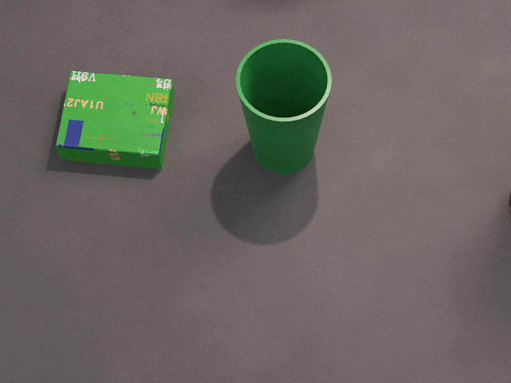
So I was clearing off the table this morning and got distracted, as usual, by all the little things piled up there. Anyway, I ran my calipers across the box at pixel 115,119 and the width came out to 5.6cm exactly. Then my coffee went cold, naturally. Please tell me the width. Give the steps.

Physical size = 5.6 cm (your figure)
Answer: 5.6 cm
